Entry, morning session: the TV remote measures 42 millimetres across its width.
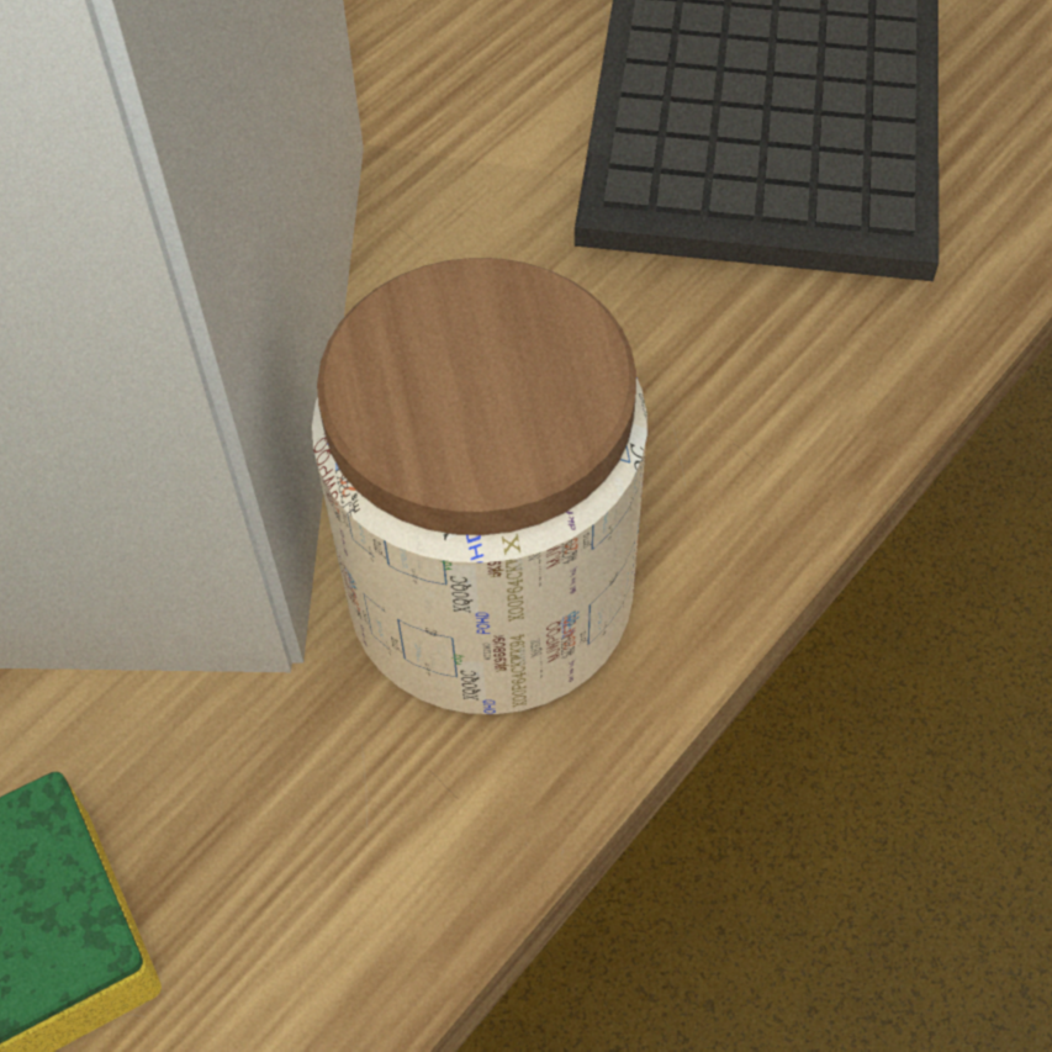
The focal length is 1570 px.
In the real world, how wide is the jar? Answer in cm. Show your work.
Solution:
Distance: about 40.8 cm
Opposite edges: (322, 485), (641, 485)
Apparent size = 641 - 322 = 319 px
True size = distance * apparent size / focal length = 40.8 * 319 / 1570 = 8.3 cm
